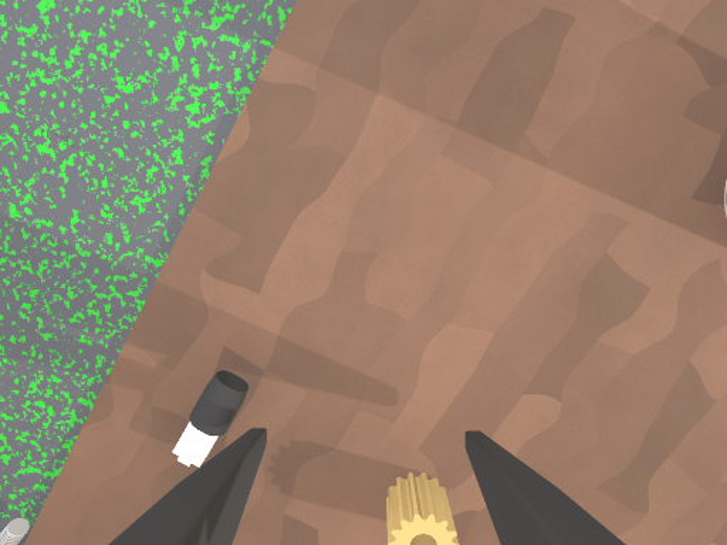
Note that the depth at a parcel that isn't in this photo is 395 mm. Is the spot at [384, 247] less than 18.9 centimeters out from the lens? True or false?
True.

